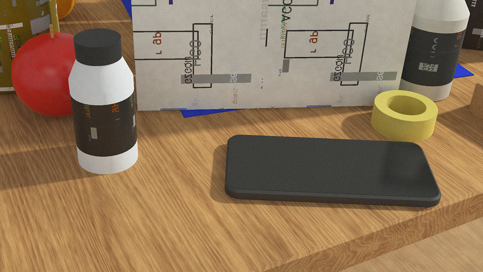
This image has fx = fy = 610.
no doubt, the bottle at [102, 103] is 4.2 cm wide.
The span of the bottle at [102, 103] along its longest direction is 10.1 cm.
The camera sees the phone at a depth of 42.7 cm.
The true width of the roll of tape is 4.9 cm.
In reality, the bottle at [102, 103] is 4.2 cm wide.
